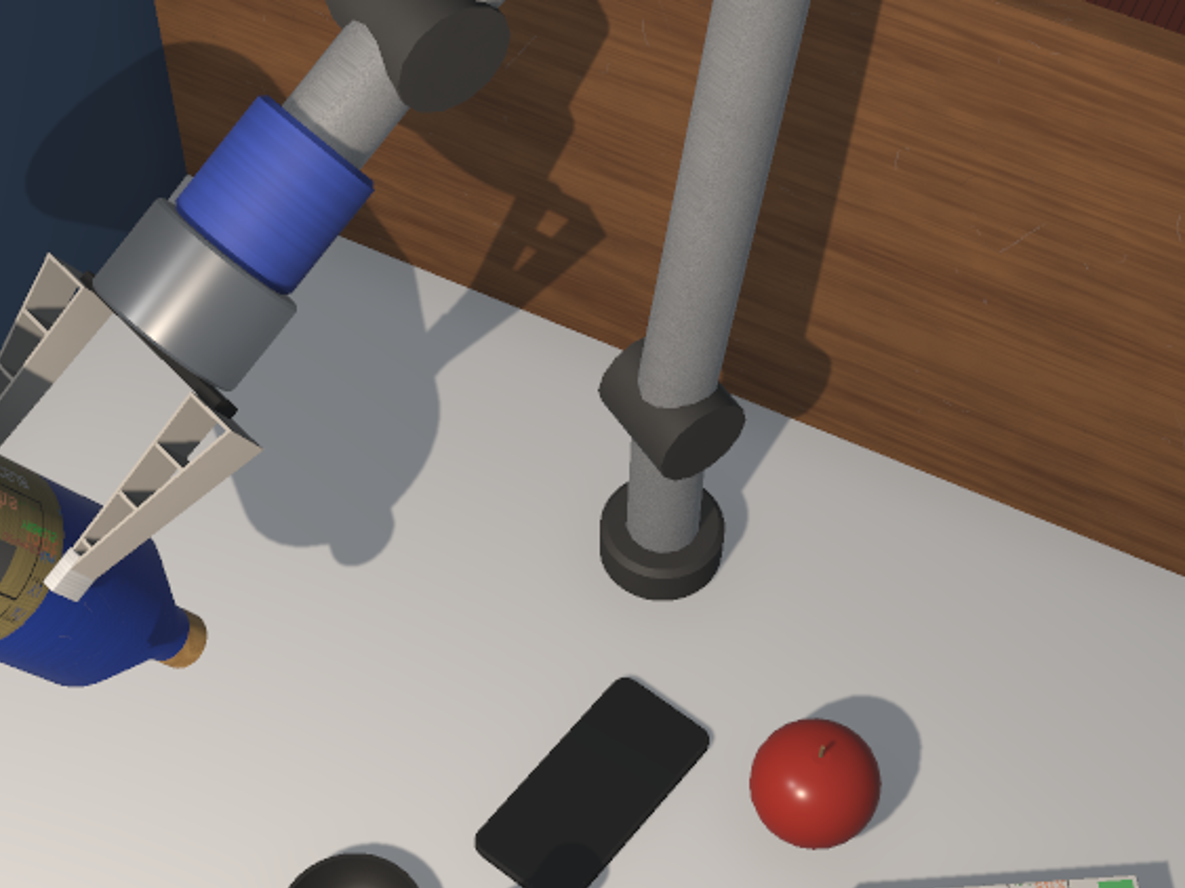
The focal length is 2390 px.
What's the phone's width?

0.07m

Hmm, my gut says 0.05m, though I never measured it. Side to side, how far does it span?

0.07m

